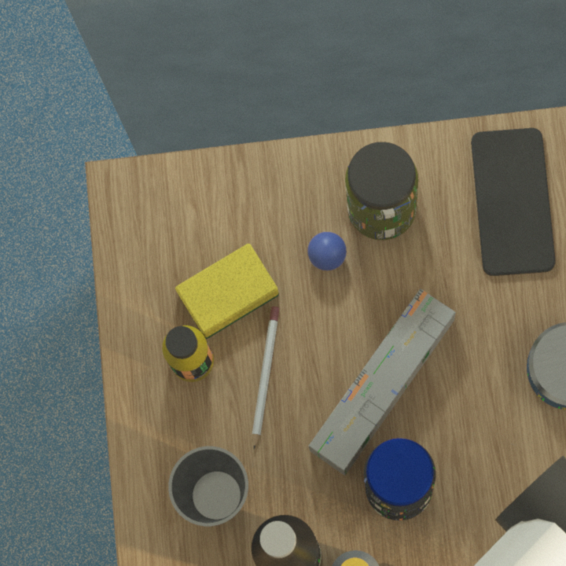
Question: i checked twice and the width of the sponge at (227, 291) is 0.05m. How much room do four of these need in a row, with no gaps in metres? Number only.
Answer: 0.2

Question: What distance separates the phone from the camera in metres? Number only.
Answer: 1.4

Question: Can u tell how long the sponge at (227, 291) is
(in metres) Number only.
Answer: 0.07

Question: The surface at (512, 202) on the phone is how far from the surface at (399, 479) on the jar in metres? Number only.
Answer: 0.28

